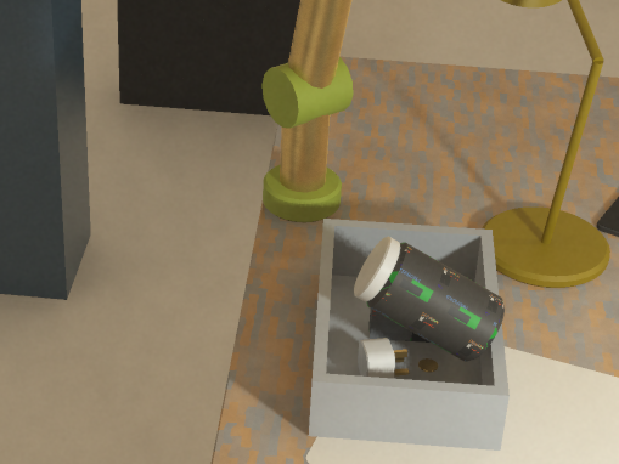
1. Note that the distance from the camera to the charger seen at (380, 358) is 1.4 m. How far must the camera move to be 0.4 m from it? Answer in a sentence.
Going by the figure you gave, it's 1 m.
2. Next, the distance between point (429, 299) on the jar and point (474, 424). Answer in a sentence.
It comes to 0.12 m.
